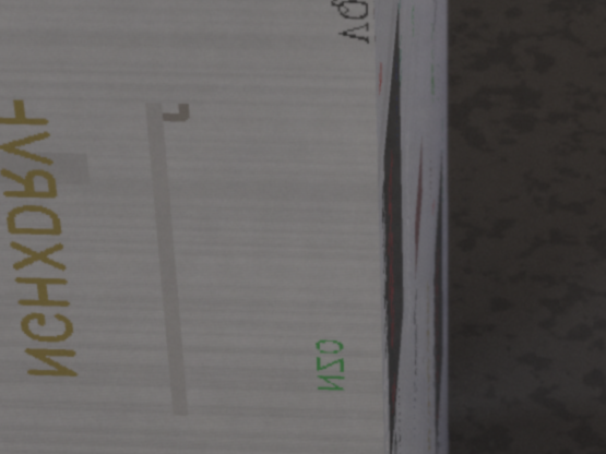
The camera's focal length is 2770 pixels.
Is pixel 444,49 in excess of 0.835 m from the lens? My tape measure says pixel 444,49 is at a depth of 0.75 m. no
